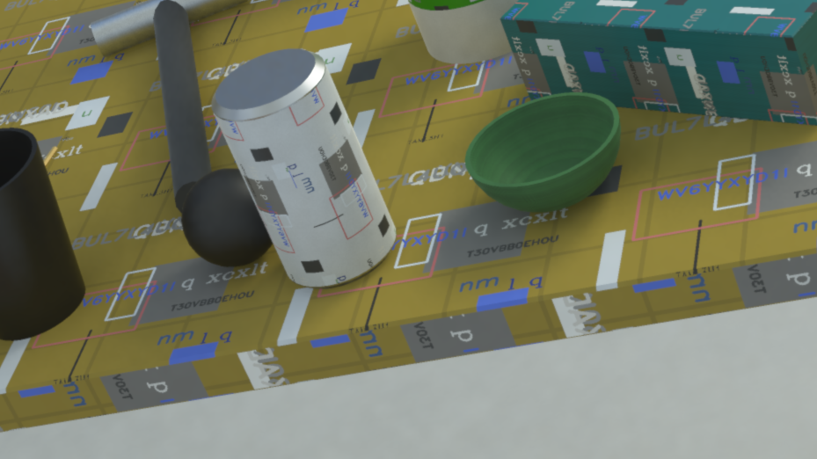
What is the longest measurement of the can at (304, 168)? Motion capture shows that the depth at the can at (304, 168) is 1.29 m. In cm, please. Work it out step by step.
Depth = 129.0 cm, as given
Endpoints: (256, 57), (352, 281)
Span in the image = √((352 - 256)² + (281 - 57)²) = 244 px
Focal length ≈ 2280 px
Physical span = depth · span in the image / focal length = 129.0 · 244 / 2280 = 13.8 cm
